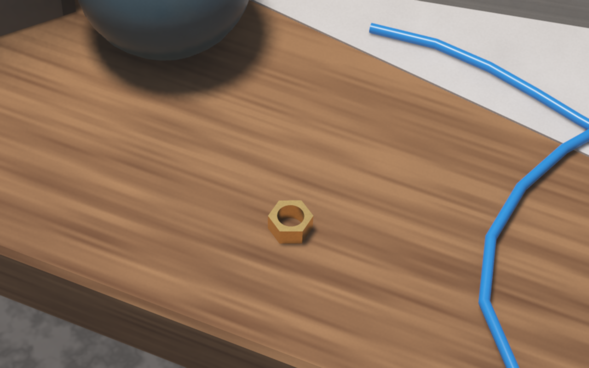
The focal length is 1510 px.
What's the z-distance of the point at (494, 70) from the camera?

21.3 inches.

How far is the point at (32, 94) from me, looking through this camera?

21 inches.

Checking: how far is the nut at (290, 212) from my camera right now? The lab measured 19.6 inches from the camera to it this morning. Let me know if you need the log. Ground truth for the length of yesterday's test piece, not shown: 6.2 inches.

19.6 inches.

